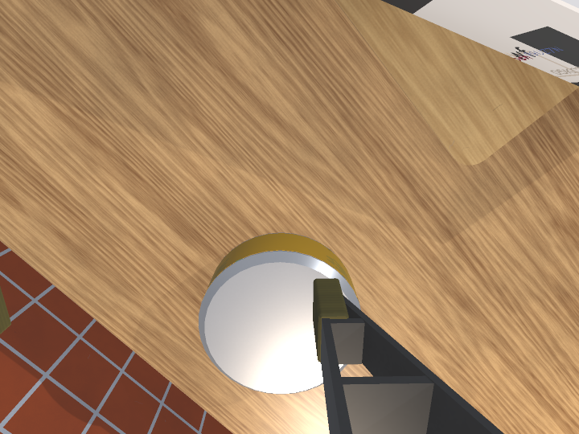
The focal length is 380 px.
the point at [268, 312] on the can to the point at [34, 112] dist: 16 cm
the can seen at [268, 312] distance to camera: 19 cm
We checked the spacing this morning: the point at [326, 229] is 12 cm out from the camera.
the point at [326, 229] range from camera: 12 cm
